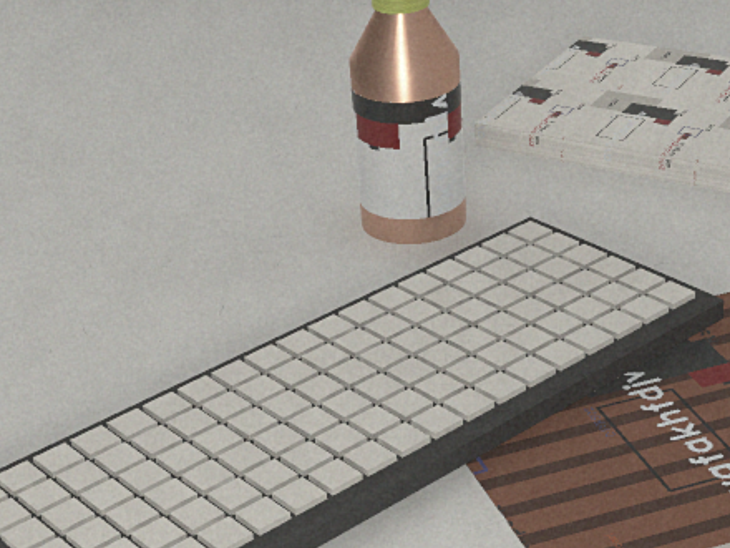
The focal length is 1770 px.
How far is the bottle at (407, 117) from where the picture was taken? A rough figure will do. 91 centimeters
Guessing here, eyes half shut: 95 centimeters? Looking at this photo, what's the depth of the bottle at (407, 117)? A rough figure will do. 91 centimeters
